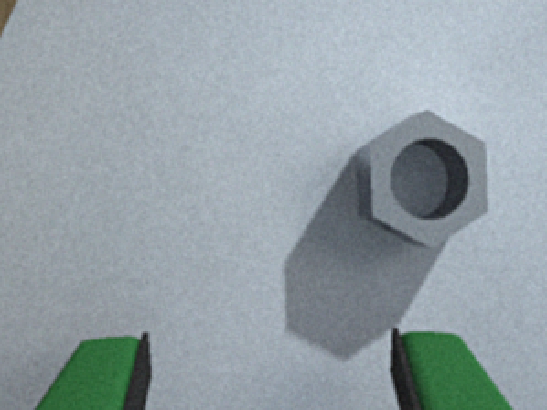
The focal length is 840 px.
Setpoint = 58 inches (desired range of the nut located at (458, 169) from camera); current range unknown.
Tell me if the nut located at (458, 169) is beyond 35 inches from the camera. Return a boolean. False
